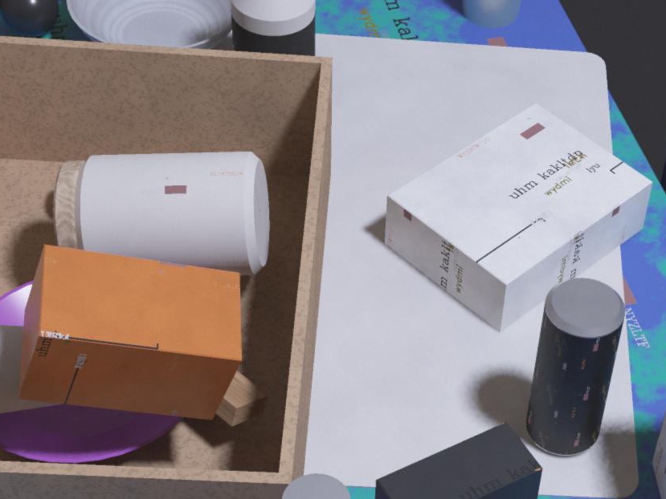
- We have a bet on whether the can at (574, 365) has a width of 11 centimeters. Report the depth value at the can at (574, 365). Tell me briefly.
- 103.9 centimeters, roughly.
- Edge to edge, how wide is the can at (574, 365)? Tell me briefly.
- 5.1 centimeters or so.
